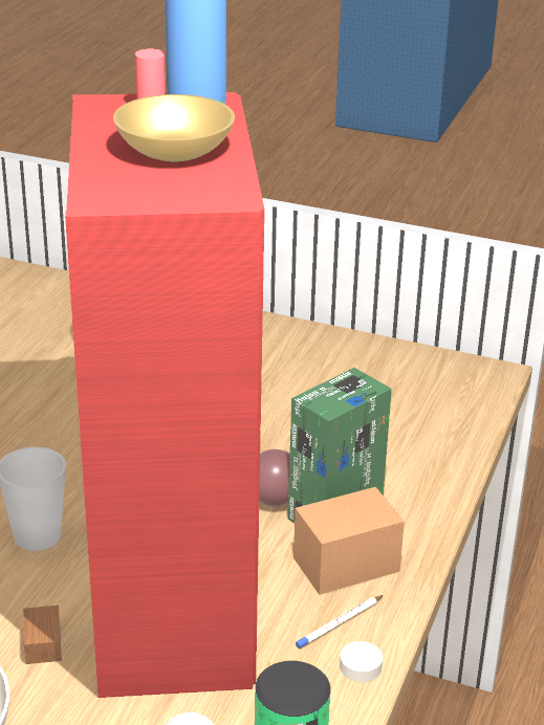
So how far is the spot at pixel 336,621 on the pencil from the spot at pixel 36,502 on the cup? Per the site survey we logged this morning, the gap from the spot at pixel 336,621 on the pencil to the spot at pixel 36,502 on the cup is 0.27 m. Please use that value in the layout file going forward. 0.27 m
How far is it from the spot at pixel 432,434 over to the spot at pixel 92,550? approx. 0.48 m
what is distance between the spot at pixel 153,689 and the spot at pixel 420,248 approx. 0.59 m
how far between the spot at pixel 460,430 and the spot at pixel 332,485 approx. 0.23 m
